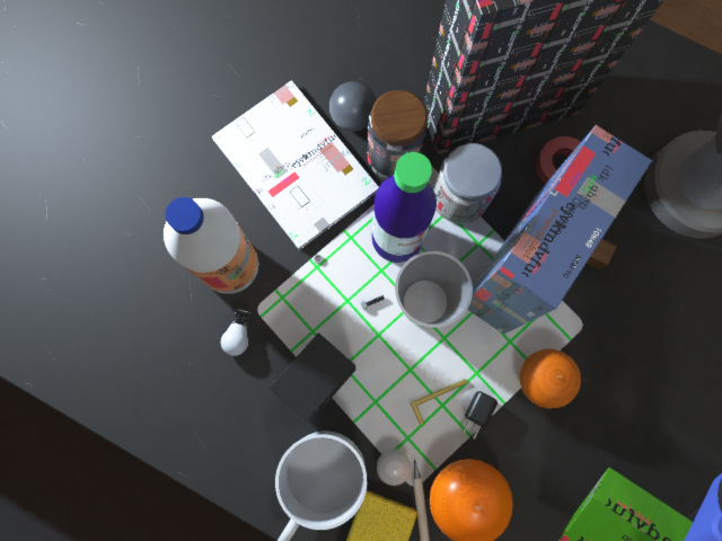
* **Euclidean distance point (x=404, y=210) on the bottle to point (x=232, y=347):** 25.6 centimetres
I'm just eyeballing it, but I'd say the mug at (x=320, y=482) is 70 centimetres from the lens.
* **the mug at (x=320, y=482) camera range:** 72.5 centimetres
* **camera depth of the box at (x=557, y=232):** 57.1 centimetres
